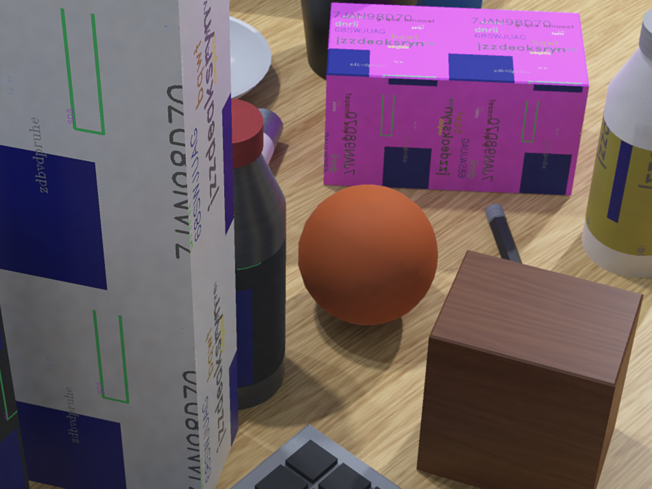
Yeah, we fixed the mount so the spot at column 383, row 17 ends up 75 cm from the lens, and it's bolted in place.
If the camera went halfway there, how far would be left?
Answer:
37.5 cm
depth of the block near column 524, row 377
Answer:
57.6 cm
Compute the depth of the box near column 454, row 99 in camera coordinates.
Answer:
72.2 cm
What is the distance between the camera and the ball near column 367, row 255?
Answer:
65 cm
